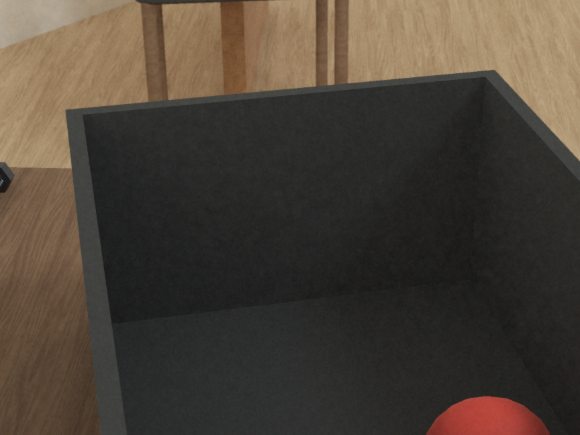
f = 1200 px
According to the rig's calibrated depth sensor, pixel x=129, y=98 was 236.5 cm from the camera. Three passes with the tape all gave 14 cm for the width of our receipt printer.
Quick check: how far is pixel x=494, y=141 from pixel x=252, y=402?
~19.2 cm

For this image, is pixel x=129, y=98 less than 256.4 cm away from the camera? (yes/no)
yes

